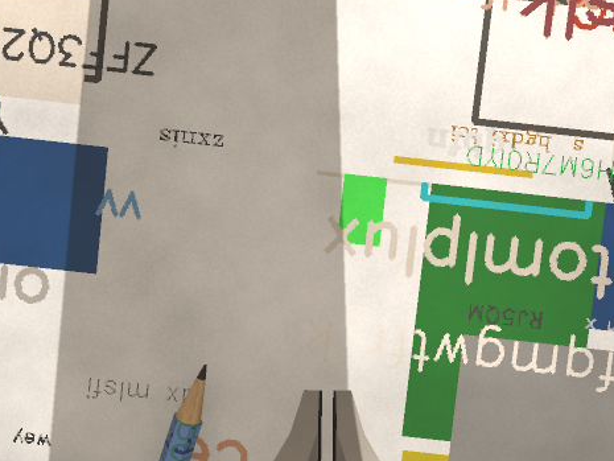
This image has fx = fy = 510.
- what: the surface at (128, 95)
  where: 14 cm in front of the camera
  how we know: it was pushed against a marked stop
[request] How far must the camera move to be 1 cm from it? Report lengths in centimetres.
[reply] 13 cm
